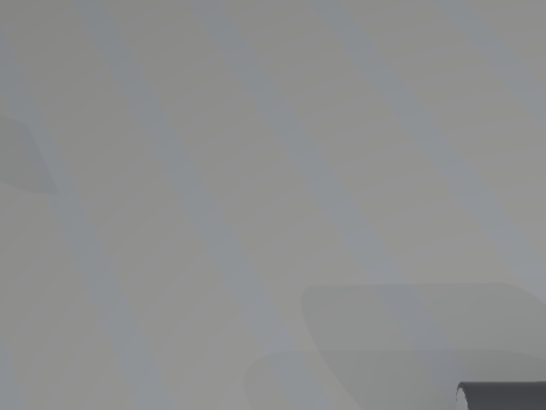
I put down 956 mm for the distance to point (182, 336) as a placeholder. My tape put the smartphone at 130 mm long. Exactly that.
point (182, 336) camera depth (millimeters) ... 227
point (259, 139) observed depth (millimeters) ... 254
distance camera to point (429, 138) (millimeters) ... 244
